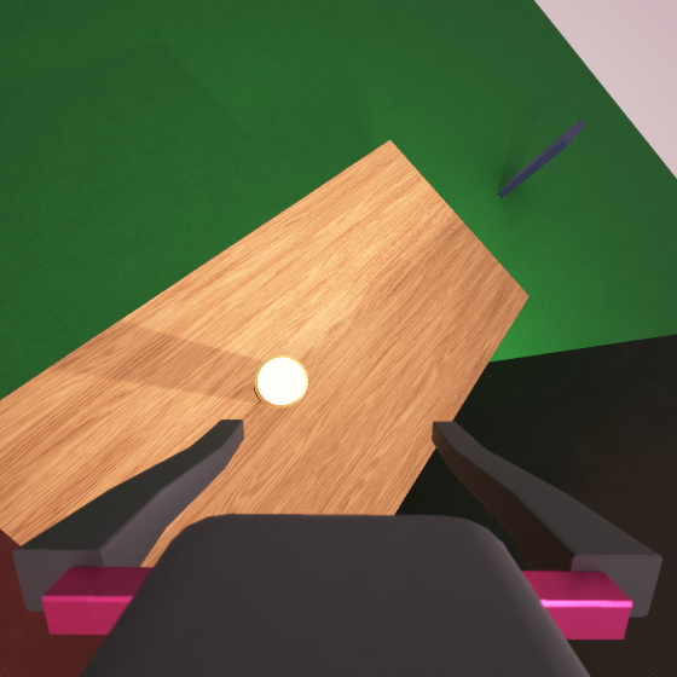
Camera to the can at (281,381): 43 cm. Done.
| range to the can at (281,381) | 43 cm |
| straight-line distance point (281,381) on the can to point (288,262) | 35 cm |
